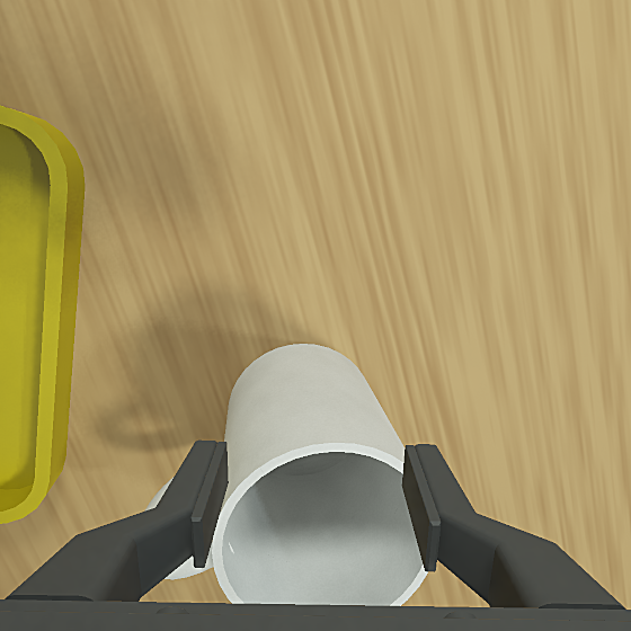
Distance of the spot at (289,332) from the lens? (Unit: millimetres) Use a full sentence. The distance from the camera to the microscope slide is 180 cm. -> Measured from the camera, the spot at (289,332) is 234 mm away.
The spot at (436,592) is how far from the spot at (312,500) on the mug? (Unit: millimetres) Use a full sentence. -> The spot at (312,500) on the mug and the spot at (436,592) are 117 mm apart.
